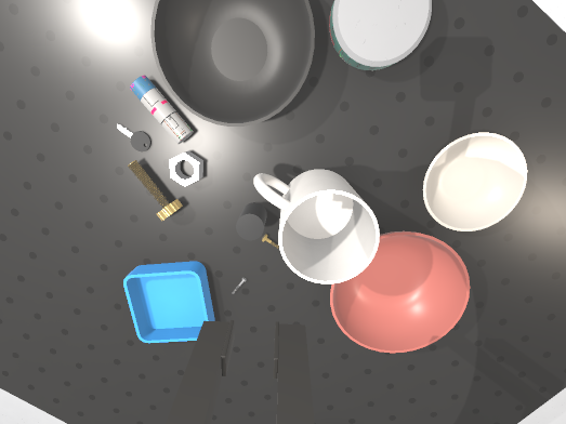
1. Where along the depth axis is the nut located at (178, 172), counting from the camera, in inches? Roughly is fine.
The depth at the nut located at (178, 172) is 14in.
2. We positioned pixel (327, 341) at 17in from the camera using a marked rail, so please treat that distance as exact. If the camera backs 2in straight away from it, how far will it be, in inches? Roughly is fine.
It works out to 19in.
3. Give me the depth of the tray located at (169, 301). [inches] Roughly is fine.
In camera coordinates, the tray located at (169, 301) has a depth of 16in.
